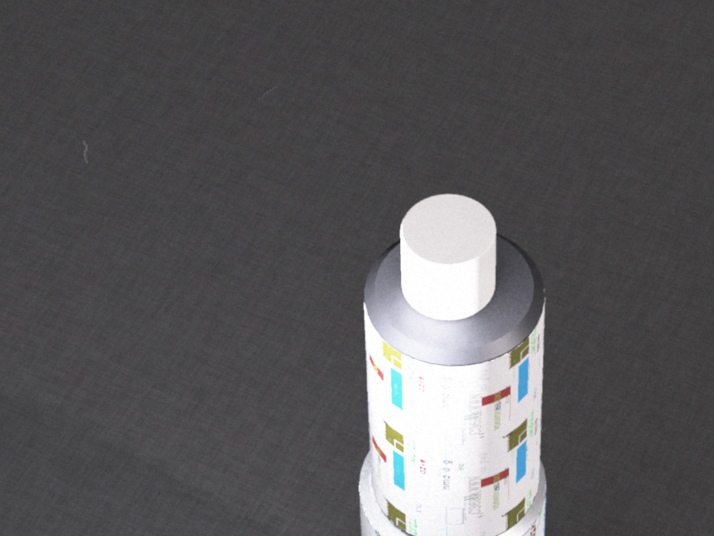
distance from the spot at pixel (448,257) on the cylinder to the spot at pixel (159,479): 387 mm.
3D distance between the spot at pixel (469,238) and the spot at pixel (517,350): 47 mm.
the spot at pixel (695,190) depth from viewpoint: 1555 mm.
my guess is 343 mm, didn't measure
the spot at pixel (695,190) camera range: 1555 mm.
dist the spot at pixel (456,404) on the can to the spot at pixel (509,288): 46 mm.
